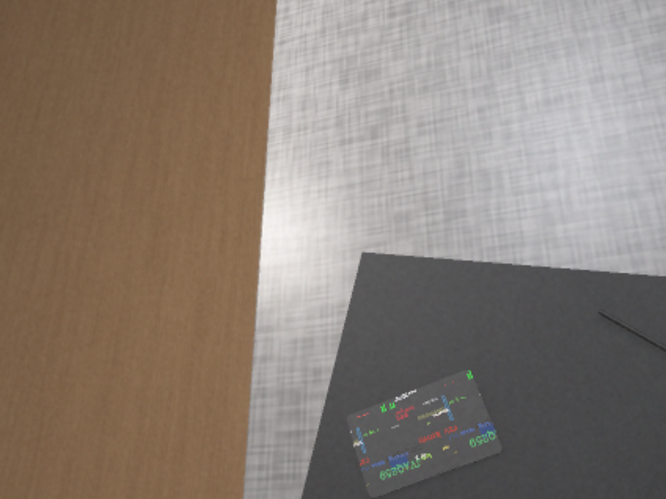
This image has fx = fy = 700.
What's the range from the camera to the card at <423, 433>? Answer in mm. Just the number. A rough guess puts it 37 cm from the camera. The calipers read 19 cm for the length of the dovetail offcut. 436
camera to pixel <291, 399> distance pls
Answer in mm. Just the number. 479
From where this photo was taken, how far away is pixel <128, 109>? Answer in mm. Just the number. 2013
